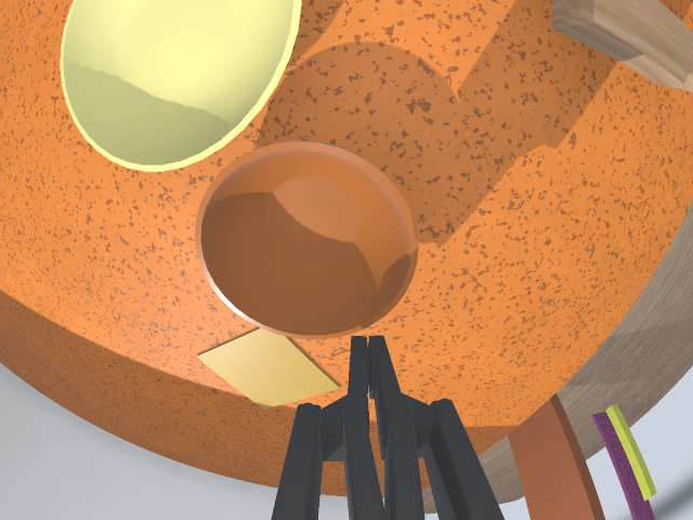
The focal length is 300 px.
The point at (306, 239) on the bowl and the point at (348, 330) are 52 mm apart.
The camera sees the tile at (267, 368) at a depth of 221 mm.
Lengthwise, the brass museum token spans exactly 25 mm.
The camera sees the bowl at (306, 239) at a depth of 159 mm.
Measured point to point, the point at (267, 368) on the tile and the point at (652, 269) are 347 mm apart.
